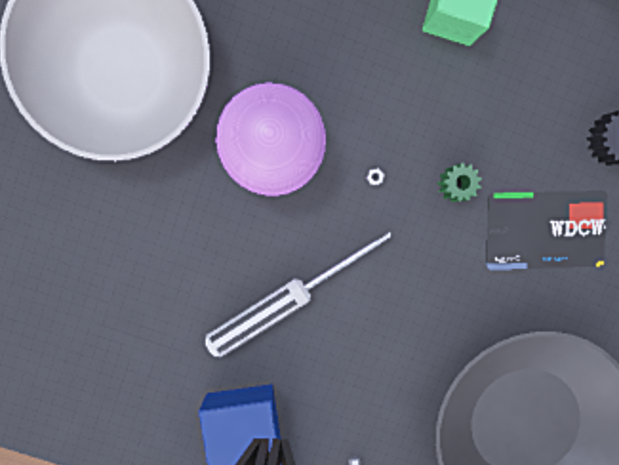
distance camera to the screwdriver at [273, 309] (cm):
35
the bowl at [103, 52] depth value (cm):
35.6
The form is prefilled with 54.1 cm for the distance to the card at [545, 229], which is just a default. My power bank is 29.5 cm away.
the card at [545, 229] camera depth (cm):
37.3
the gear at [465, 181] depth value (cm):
36.3
